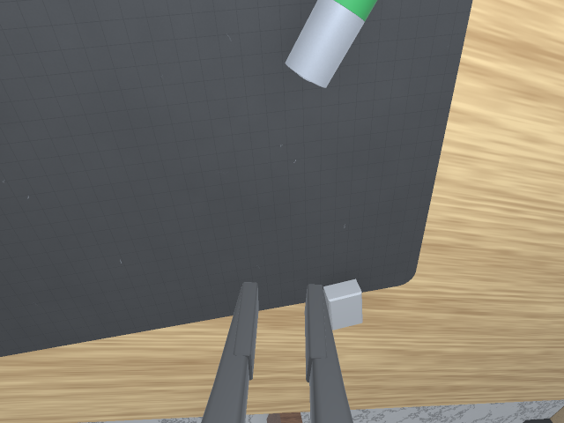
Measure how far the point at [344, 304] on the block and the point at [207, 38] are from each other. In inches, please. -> 8.8 inches
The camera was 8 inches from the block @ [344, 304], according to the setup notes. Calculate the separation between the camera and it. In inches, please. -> 8 inches
